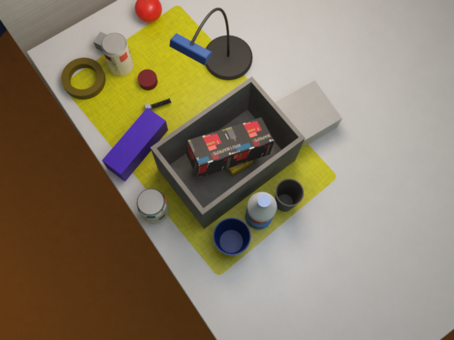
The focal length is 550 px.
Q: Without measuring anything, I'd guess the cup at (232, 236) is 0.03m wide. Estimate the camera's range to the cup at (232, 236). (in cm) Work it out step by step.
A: Actual size ≈ 9.1 cm
Endpoints: (215, 228), (248, 244)
Size in pixels = √((248 - 215)² + (244 - 228)²) = 37 px
Distance = focal length × actual size / size in pixels = 550 × 9.1 / 37 = 135.3 cm
